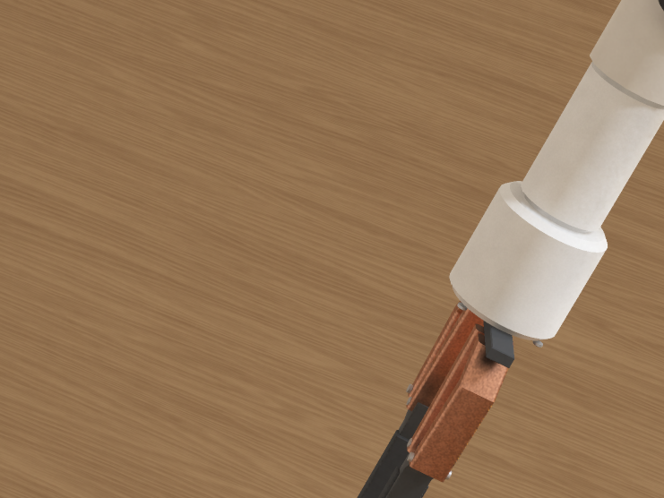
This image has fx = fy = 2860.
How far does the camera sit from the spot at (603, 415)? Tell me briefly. 3.62 m from the camera.
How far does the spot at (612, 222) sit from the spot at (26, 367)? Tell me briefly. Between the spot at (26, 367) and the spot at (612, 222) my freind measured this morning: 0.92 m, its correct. Straight line: 0.92 m.
